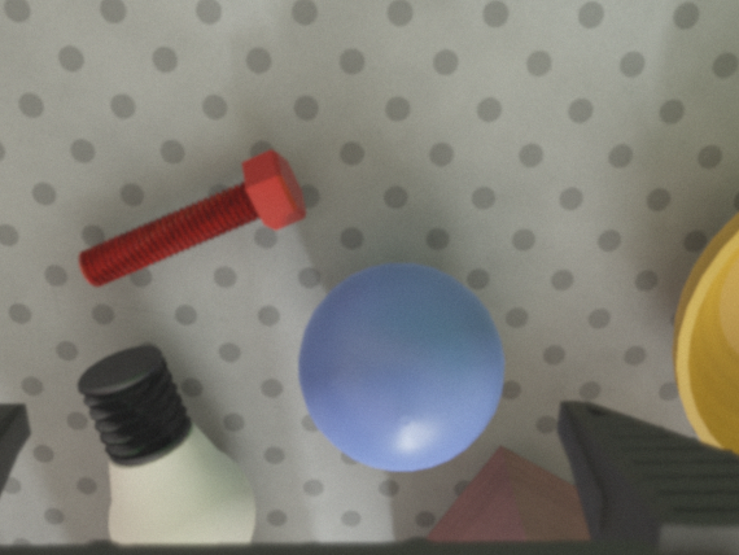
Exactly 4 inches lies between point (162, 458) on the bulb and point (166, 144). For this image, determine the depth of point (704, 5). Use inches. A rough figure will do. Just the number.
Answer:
10
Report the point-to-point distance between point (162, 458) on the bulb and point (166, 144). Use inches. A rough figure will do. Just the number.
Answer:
4
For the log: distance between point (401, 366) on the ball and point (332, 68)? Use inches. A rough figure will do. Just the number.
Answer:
4
